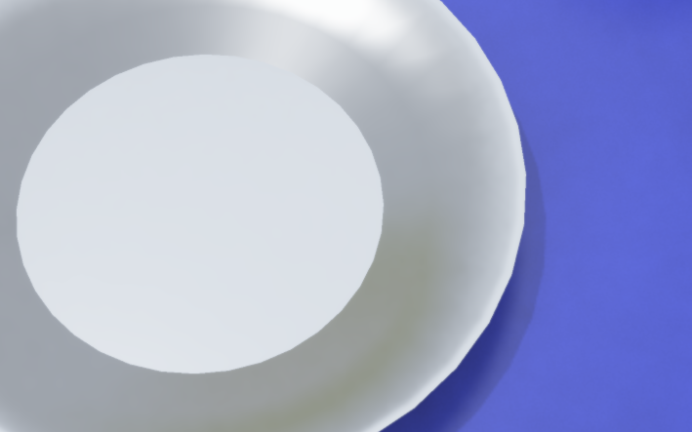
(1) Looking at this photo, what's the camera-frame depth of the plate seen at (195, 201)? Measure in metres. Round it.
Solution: 0.65 m
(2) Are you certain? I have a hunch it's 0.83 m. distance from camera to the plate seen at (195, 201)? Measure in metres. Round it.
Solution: 0.65 m
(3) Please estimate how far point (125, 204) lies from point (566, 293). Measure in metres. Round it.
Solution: 0.14 m
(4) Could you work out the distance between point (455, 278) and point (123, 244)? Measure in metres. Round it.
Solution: 0.1 m
